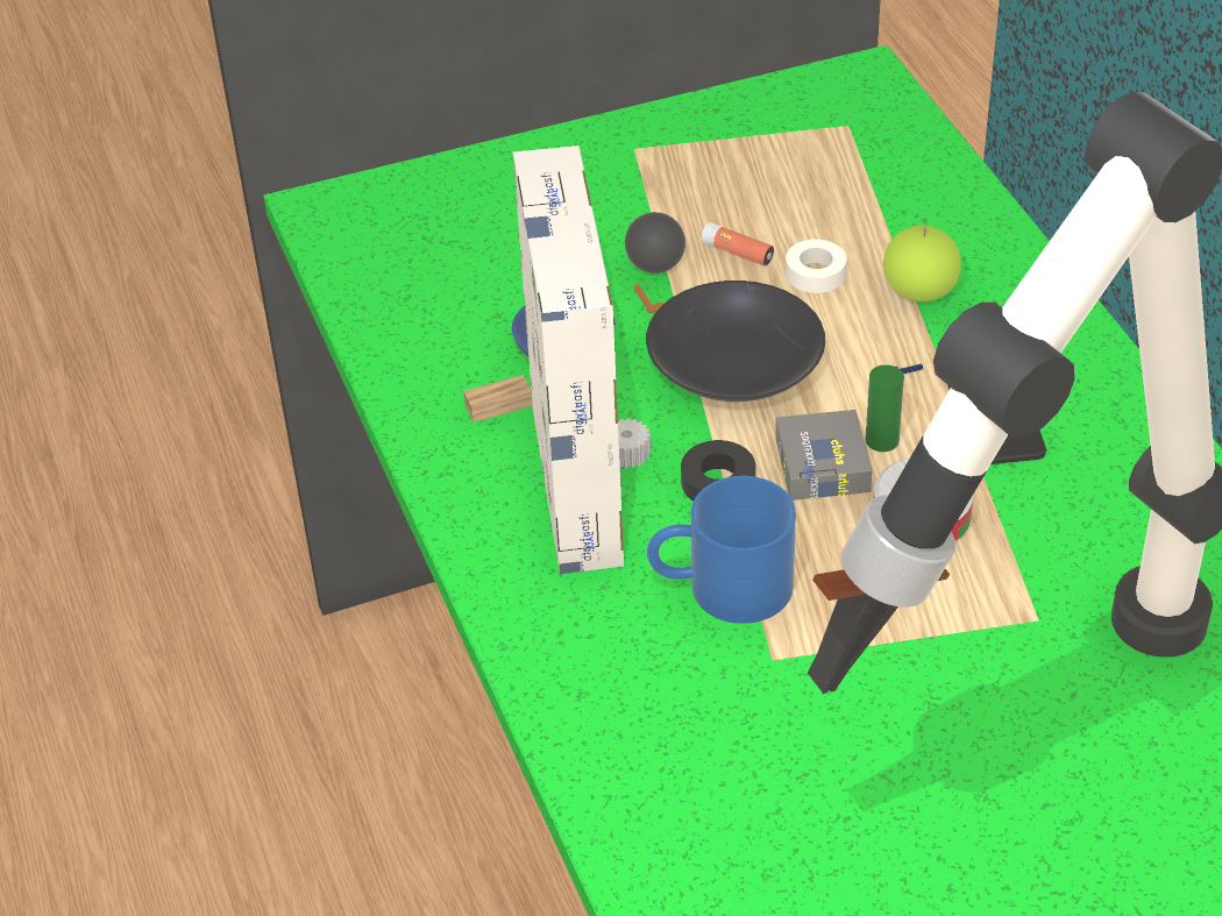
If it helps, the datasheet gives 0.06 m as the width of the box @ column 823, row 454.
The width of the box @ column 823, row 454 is 0.06 m.
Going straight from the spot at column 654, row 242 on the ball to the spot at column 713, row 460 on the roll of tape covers 0.21 m.
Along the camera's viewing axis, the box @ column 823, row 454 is 1.58 m out.
